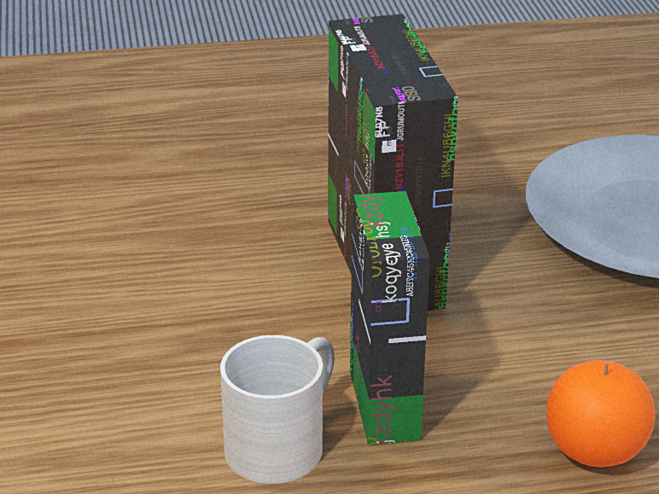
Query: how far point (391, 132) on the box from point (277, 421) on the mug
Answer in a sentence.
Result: Between point (391, 132) on the box and point (277, 421) on the mug, the distance is 0.248 m.
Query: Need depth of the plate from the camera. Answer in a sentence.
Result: The plate is at a depth of 1.381 m.
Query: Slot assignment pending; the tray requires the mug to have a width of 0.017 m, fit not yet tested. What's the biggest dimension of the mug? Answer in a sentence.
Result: The longest visible dimension of the mug is 0.106 m.
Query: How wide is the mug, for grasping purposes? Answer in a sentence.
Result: The span of the mug from edge to edge is 0.07 m.
